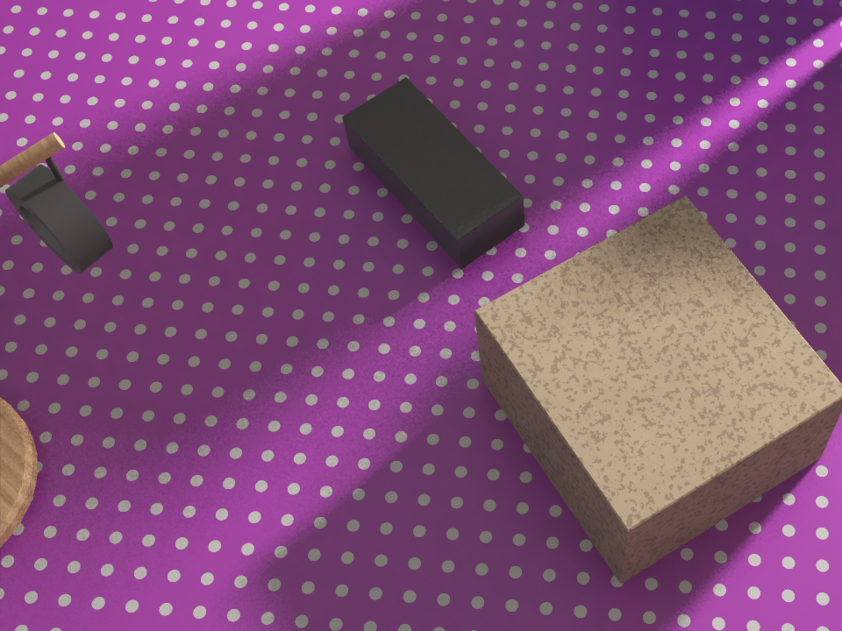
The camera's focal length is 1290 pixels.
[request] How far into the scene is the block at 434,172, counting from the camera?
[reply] Around 784 mm
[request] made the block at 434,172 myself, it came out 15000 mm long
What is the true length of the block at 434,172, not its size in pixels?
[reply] I think there's been a mix-up: it looks like 123 mm, not 15000 mm.
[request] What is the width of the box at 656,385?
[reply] Around 155 mm
